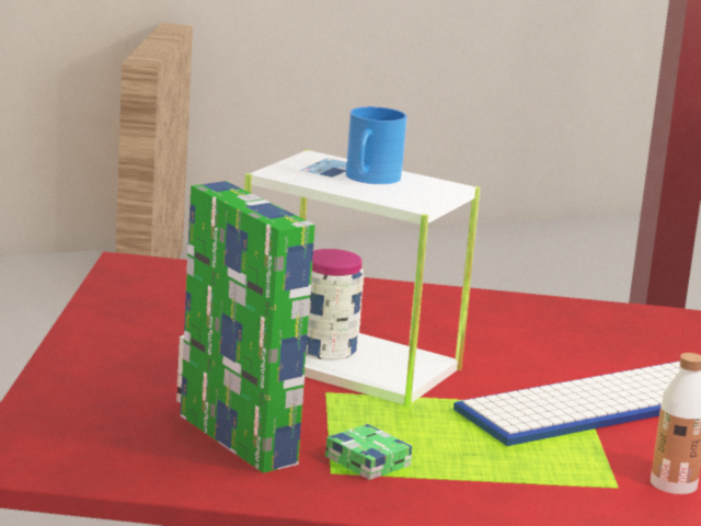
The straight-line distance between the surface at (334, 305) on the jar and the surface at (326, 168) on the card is 0.2 m.
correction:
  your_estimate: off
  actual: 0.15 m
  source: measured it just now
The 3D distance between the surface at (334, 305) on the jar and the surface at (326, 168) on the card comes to 0.15 m.
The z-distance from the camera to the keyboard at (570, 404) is 1.89 m.
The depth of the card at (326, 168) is 1.95 m.
